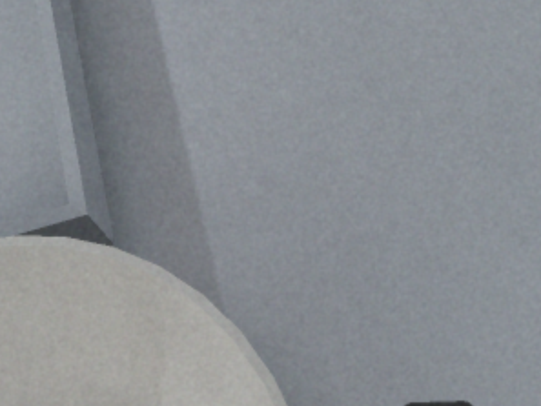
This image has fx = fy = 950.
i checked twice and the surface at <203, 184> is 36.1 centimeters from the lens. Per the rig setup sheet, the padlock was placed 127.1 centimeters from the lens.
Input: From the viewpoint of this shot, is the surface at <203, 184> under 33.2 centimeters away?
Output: no
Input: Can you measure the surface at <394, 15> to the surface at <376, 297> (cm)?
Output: 11.5 centimeters
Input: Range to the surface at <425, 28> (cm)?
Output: 37.2 centimeters
